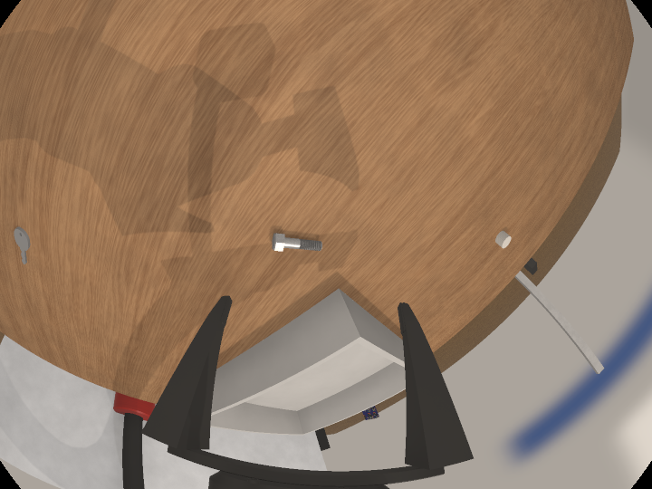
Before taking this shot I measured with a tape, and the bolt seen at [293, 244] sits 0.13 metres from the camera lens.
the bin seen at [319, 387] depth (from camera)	0.27 metres
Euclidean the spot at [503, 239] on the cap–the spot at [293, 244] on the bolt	0.2 metres
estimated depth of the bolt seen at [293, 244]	0.13 metres
